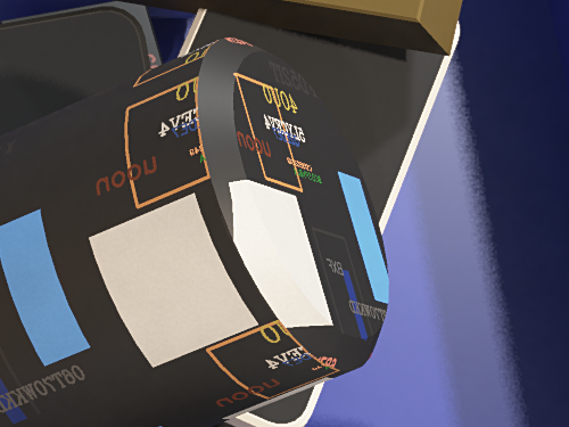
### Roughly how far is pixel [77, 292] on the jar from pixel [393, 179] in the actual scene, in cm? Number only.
15.9

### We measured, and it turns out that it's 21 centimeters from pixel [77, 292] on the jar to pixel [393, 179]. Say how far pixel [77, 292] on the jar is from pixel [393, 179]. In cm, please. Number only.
21

